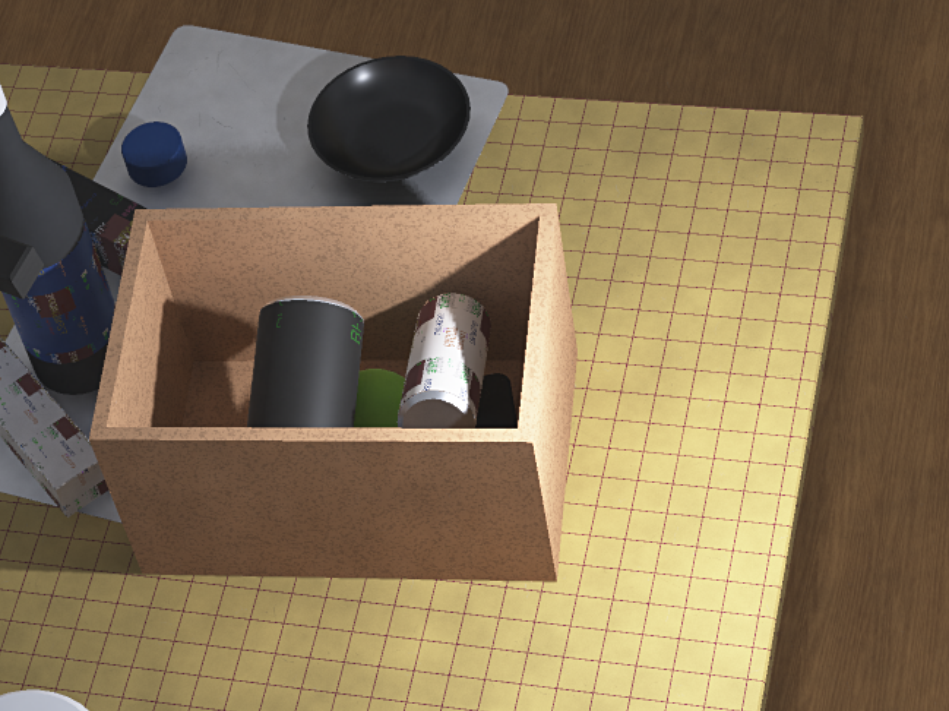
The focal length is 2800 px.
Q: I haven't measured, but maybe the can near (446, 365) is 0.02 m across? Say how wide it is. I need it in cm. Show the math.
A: Depth ≈ 192.3 cm
Opposite edges: (410, 357), (482, 369)
Apparent size = √((482 - 410)² + (369 - 357)²) = 73 px
True size = depth × apparent size / focal length = 192.3 × 73 / 2800 = 5.0 cm
